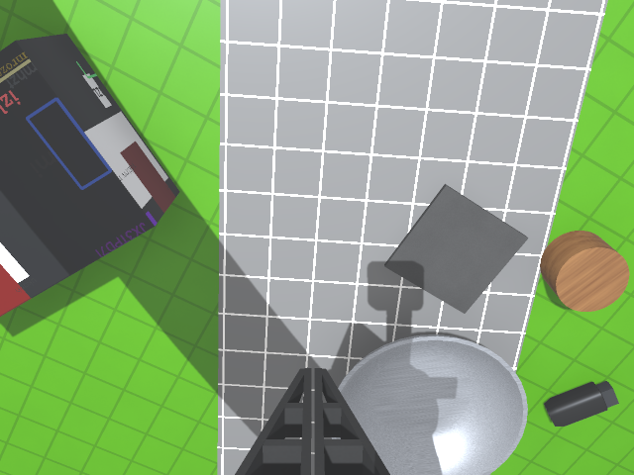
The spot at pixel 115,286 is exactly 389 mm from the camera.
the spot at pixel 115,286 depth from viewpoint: 389 mm.
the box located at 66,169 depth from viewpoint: 294 mm.
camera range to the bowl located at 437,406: 421 mm.
